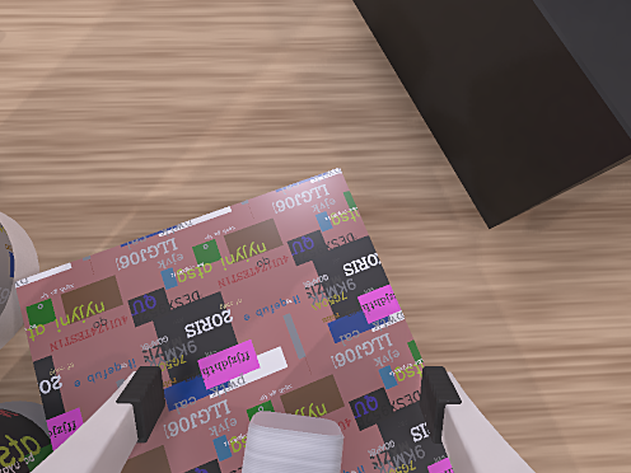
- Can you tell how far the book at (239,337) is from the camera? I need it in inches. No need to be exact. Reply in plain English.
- Estimated at 5 inches.
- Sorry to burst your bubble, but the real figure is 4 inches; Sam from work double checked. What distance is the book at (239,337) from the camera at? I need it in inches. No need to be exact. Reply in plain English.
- Using the given value, 4 inches.
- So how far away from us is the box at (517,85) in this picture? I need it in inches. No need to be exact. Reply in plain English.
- The camera is 4 inches from the box at (517,85).
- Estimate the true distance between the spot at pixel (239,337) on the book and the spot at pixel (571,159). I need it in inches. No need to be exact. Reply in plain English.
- I get 3 inches.
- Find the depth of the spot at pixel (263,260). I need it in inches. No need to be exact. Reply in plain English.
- Depth: 4 inches.
